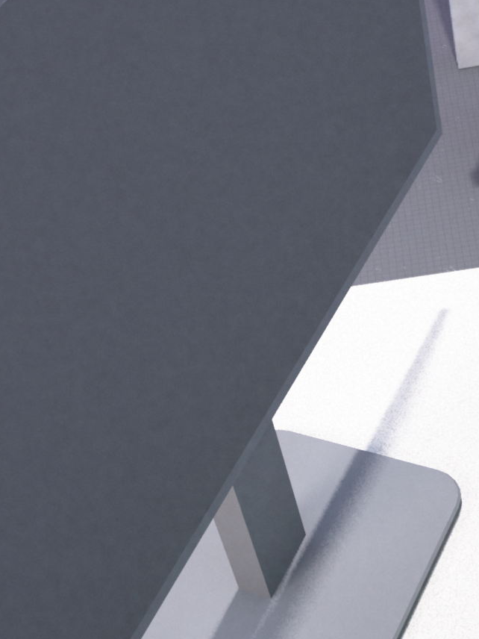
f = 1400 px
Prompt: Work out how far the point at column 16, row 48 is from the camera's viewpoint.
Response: 574 millimetres.

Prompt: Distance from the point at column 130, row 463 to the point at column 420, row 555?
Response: 293 millimetres.

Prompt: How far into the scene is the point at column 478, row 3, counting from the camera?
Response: 2756 millimetres.

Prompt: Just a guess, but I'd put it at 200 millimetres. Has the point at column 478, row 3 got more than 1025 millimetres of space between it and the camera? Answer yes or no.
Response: Yes.

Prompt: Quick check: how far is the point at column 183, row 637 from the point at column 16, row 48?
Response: 486 millimetres.

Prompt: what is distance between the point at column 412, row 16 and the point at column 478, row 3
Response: 1907 millimetres.

